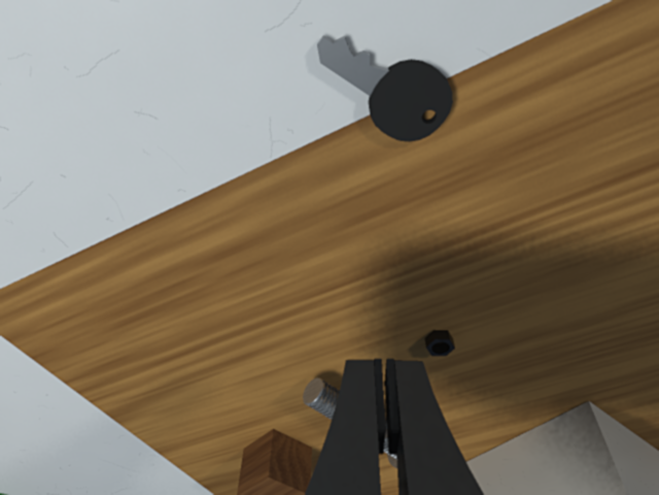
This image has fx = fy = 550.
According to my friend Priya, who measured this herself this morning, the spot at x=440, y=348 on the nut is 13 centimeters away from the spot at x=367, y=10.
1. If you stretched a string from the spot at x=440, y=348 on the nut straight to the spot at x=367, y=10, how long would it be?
13 centimeters
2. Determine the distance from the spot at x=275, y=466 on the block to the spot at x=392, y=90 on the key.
17.5 centimeters
